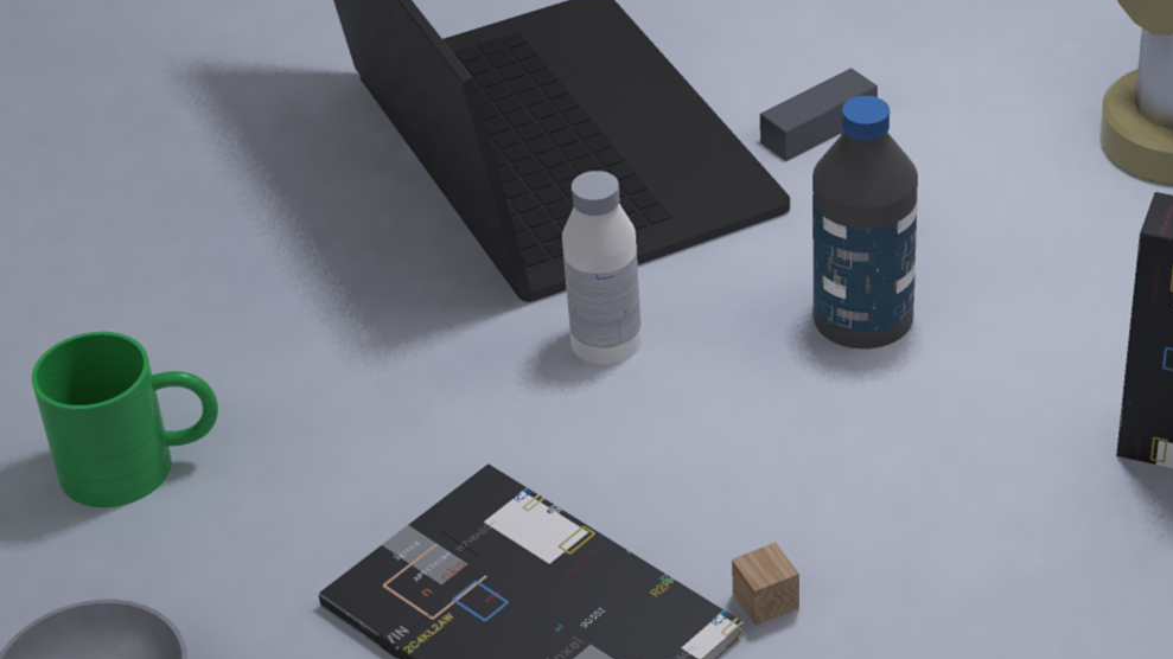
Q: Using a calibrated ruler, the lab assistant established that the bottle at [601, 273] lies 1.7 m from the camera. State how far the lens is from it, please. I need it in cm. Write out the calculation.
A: Distance = 170.0 cm (as stated)
So the depth is 170.0 cm.
